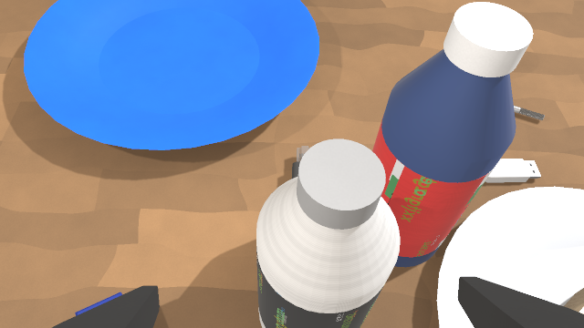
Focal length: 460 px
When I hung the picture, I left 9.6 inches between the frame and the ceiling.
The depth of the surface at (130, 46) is 15.5 inches.
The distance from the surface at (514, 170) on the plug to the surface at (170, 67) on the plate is 10.9 inches.
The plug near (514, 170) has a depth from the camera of 13 inches.
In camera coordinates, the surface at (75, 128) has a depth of 12.3 inches.
